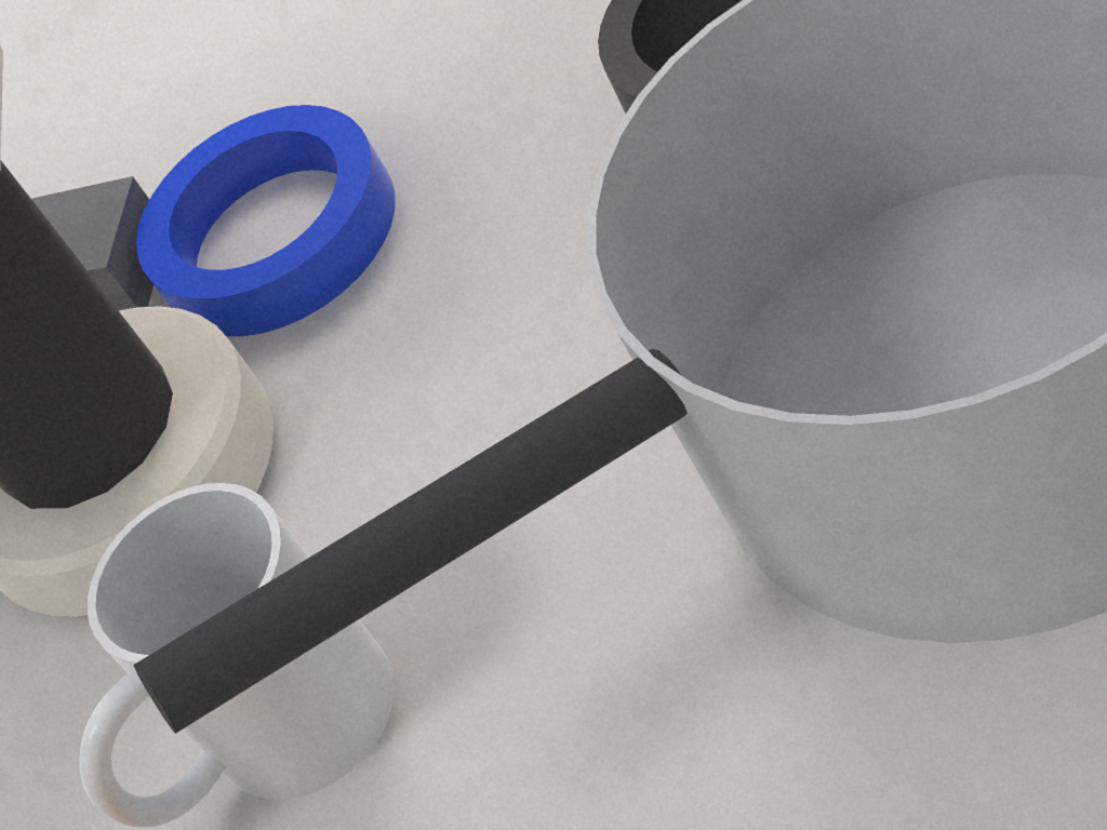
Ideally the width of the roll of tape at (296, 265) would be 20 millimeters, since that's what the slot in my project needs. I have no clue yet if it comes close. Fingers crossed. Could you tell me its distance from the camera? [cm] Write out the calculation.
Actual span ≈ 10.3 cm
Edge pixels: (165, 297), (370, 144)
Span in the image = √((370 − 165)² + (297 − 144)²) = 256 px
Focal length ≈ 2200 px
Distance = focal length × actual span / span in the image = 2200 × 10.3 / 256 = 88.5 cm
